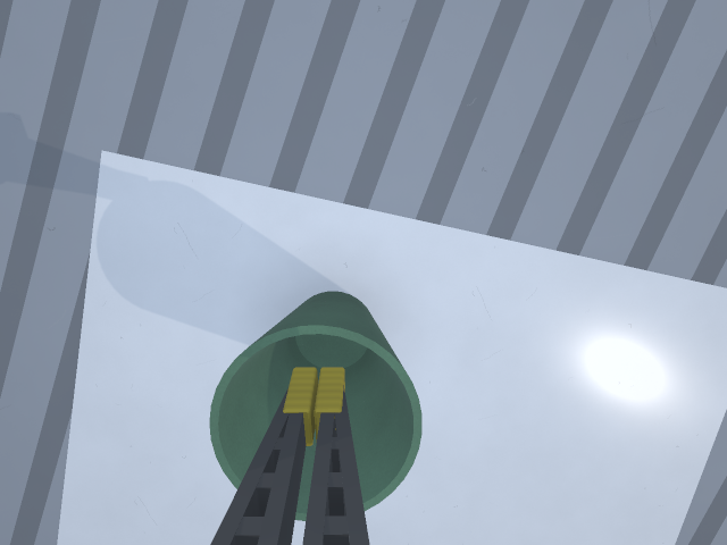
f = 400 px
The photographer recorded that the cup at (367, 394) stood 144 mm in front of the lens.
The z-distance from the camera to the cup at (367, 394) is 144 mm.
